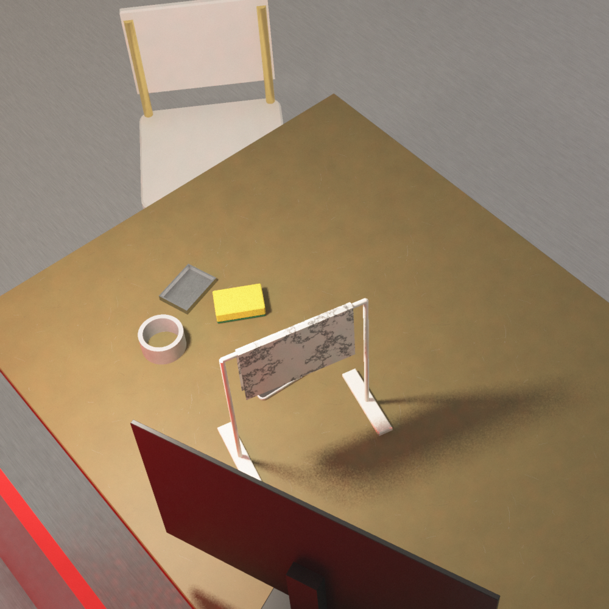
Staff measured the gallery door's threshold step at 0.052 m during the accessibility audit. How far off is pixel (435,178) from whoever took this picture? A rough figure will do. 2.6 m
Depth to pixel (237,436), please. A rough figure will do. 2.1 m
